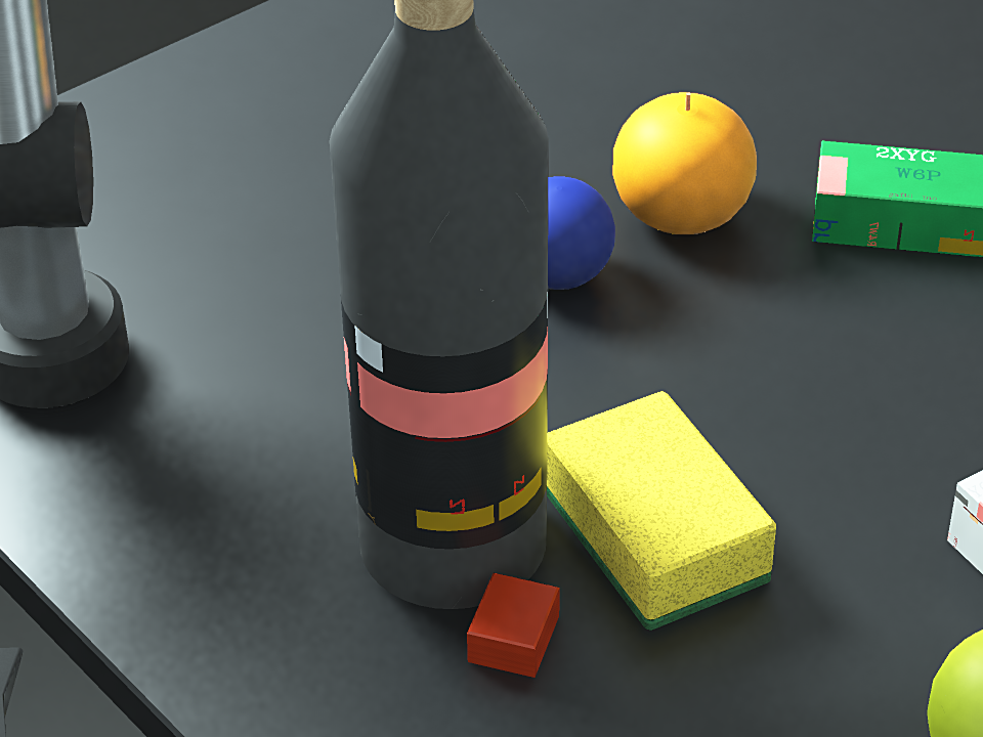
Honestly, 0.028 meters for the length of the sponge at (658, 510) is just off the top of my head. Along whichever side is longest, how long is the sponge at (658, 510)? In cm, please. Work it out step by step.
Depth ~ 105.9 cm
Edges: (592, 417), (726, 598)
Size in pixels = sqrt((726 - 592)**2 + (598 - 417)**2) = 225 px
Focal length ~ 2280 px
Physical size = depth * size in pixels / focal length = 105.9 * 225 / 2280 = 10.5 cm
